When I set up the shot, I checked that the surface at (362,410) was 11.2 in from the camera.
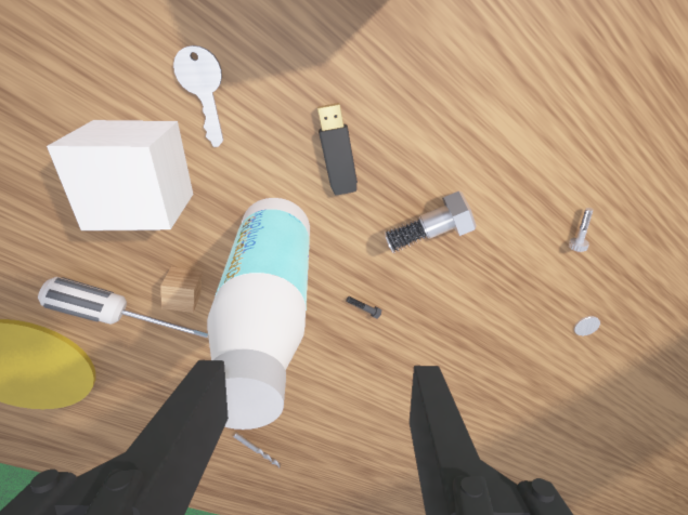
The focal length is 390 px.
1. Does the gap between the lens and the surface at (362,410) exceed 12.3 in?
no
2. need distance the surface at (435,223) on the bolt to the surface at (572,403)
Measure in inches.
8.4
